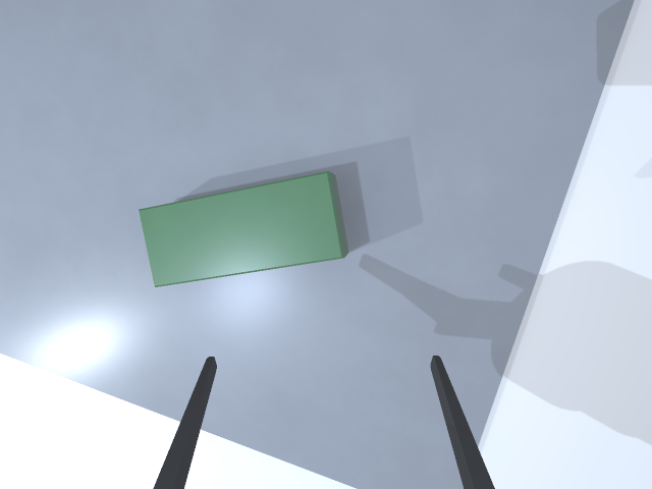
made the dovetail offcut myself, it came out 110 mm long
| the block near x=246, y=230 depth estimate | 218 mm |
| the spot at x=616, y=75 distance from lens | 205 mm |
